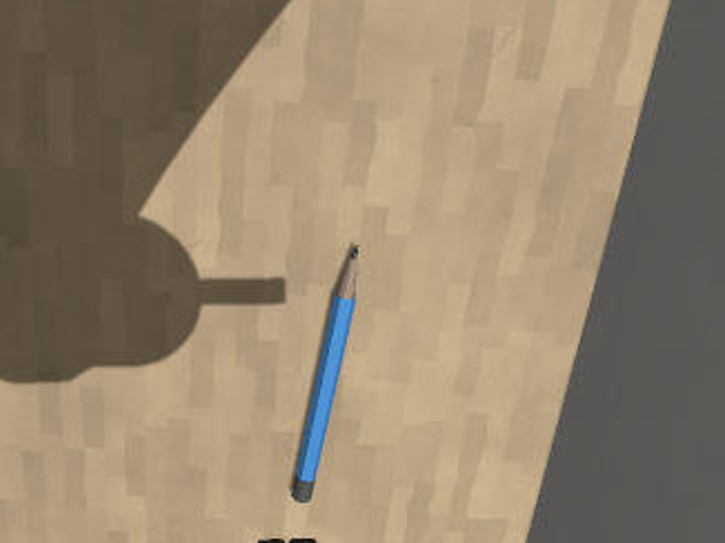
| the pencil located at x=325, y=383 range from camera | 12 inches |
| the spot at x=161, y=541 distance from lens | 13 inches |
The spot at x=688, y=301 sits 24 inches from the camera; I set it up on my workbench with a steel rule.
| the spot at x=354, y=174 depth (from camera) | 11 inches |
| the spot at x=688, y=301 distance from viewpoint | 24 inches |
